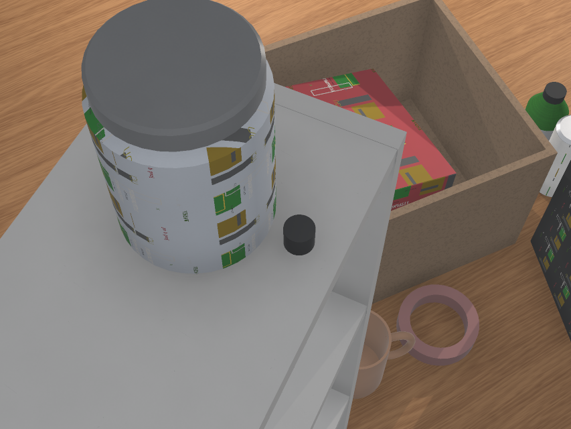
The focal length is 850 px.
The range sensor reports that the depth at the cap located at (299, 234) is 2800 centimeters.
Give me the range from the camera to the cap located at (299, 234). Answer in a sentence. Roughly 44.6 centimeters. The 2800 centimeters figure must have the wrong number or unit.
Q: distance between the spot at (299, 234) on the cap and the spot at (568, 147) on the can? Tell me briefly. 79.2 centimeters
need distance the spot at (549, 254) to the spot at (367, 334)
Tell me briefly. About 27.7 centimeters.
